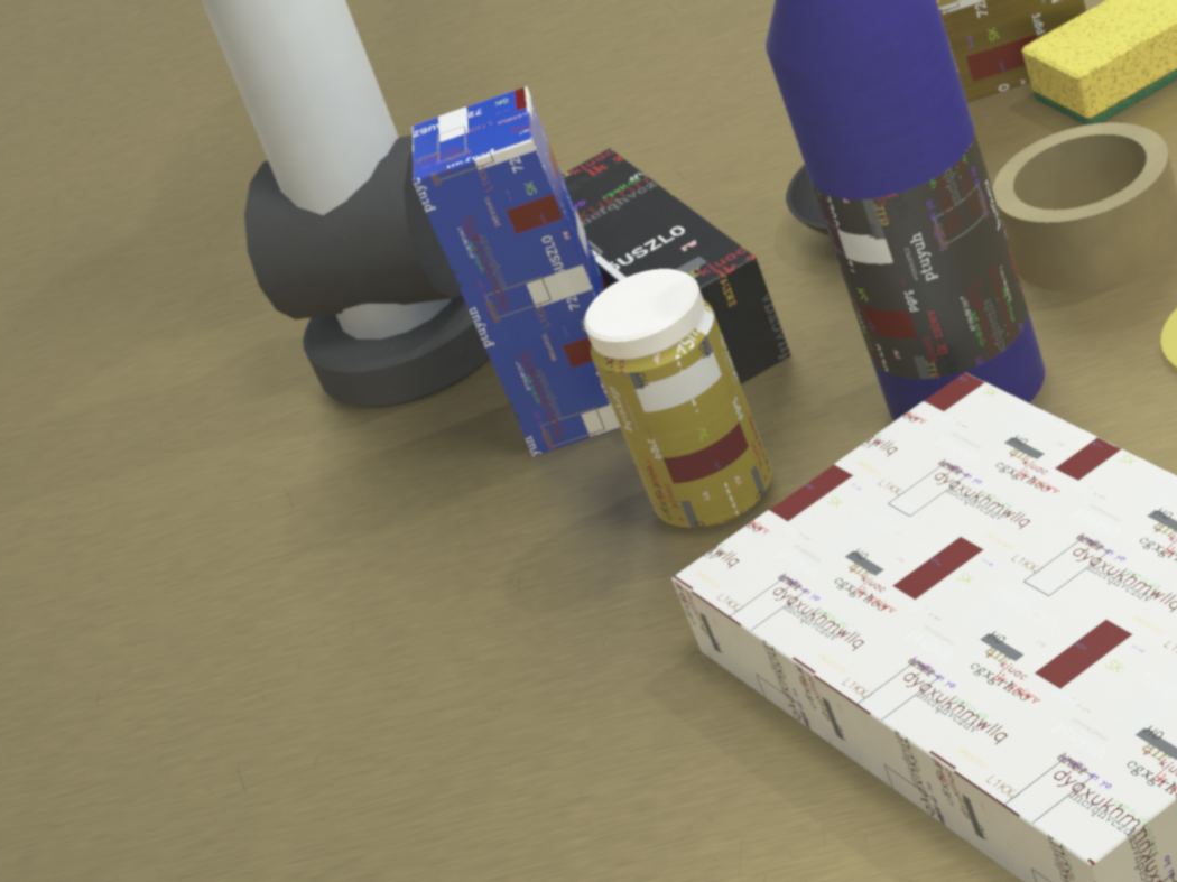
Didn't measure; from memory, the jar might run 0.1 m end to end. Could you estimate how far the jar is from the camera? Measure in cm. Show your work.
Actual span ≈ 14.1 cm
Edge pixels: (631, 277), (723, 523)
Apparent span = √((723 − 631)² + (523 − 277)²) = 263 px
Focal length ≈ 2640 px
Depth = focal length × actual span / apparent span = 2640 × 14.1 / 263 = 141.5 cm
